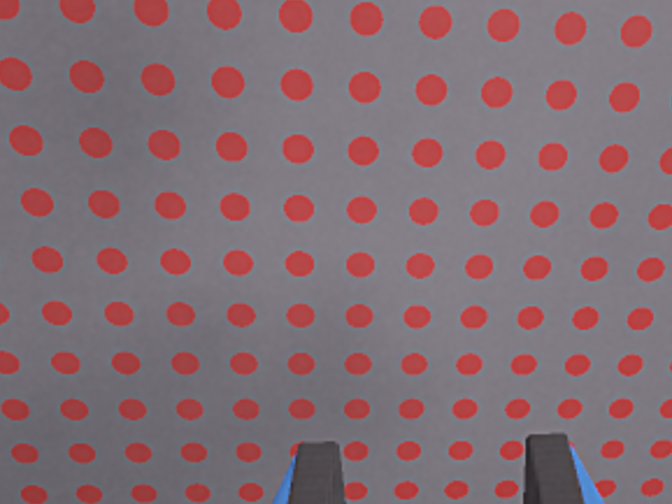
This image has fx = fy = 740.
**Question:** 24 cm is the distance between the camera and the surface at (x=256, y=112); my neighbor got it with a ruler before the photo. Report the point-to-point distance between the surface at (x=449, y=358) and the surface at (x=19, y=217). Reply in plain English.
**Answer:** The distance from the surface at (x=449, y=358) to the surface at (x=19, y=217) is 16 cm.

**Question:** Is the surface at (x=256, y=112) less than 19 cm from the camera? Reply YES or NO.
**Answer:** NO

